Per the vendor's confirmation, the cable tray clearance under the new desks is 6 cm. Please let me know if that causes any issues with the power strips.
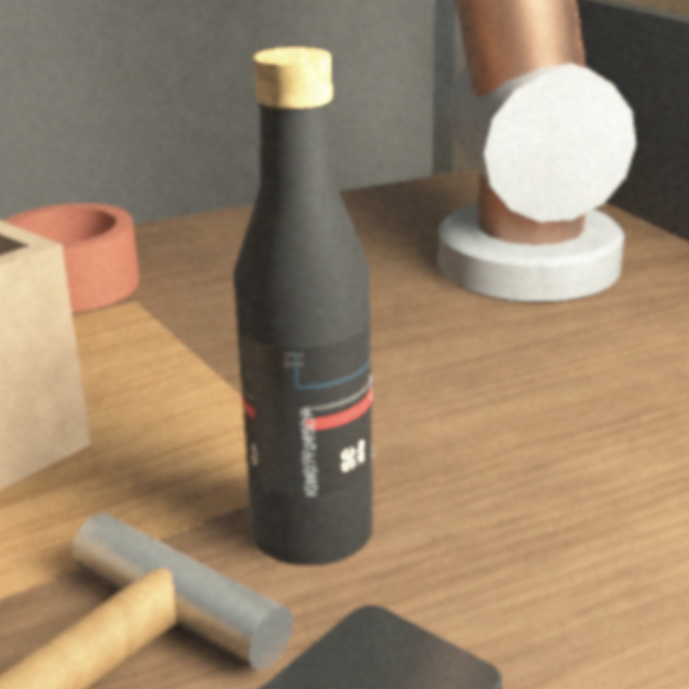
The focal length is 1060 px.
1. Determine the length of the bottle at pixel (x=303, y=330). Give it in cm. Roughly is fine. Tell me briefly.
close to 23 cm
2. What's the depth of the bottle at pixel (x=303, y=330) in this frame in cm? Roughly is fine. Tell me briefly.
Depth: 45 cm.
